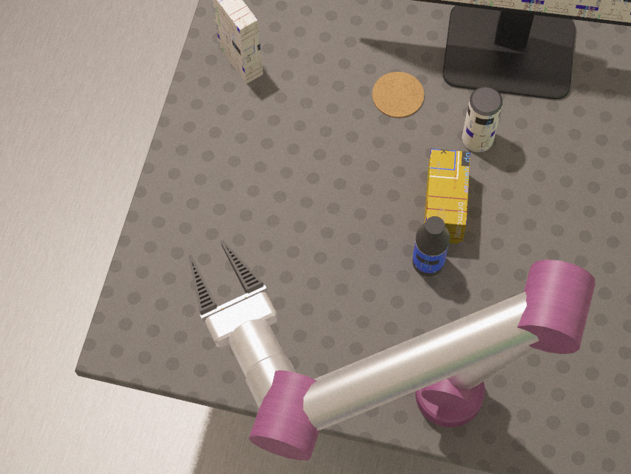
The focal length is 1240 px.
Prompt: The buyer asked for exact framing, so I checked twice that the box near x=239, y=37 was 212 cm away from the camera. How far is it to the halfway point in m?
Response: 1.06 m

